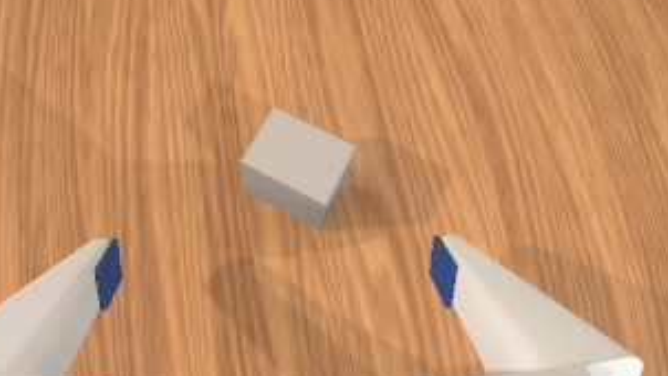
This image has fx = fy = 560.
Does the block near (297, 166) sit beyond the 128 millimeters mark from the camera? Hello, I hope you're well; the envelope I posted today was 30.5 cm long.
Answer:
yes
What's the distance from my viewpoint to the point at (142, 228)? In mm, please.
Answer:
196 millimeters
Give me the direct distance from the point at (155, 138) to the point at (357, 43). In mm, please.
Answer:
92 millimeters
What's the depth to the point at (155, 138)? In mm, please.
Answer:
207 millimeters
